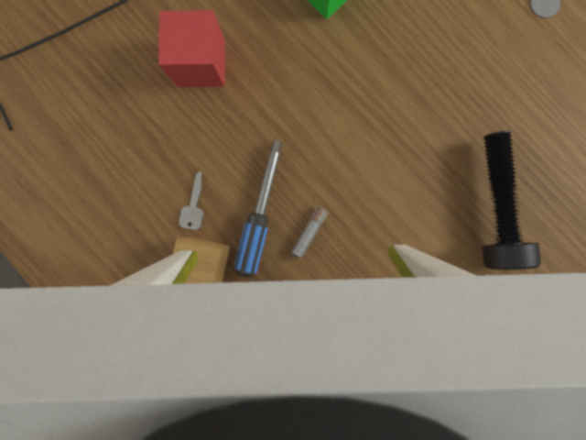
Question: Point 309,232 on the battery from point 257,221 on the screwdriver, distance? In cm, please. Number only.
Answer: 4.3

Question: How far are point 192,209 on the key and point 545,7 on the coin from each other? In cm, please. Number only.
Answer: 34.2

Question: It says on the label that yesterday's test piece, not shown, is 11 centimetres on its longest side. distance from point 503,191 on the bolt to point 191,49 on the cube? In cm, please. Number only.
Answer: 25.9

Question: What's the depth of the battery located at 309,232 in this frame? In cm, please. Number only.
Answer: 28.8

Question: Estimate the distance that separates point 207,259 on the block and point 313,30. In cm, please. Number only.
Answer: 21.2

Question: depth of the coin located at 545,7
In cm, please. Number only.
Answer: 30.2

